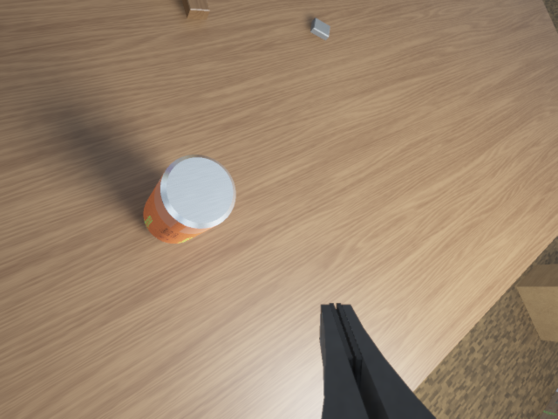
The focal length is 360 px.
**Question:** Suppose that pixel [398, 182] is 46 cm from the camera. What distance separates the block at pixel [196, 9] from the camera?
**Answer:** 35.6 cm

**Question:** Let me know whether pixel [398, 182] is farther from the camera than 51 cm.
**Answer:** No

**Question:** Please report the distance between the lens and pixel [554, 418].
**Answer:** 158.3 cm

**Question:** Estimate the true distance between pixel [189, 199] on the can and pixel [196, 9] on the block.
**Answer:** 23 cm

